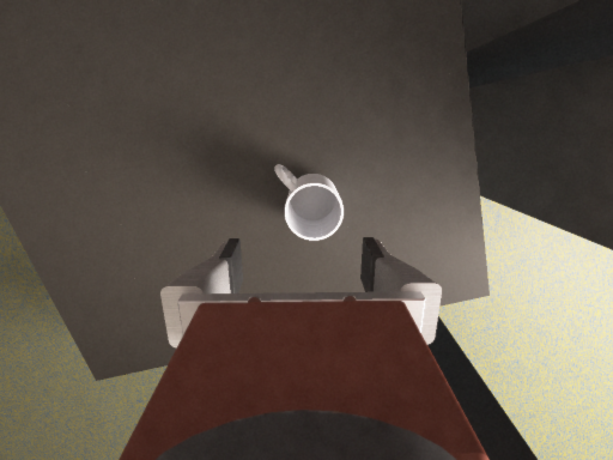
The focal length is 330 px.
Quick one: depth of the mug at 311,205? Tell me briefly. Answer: The mug at 311,205 sits about 19.6 inches away.
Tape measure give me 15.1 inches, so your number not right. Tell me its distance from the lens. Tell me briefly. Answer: It's 15.1 inches.
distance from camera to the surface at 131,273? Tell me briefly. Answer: It's 16.3 inches away.
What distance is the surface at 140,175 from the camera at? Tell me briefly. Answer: The camera is 14.8 inches from the surface at 140,175.
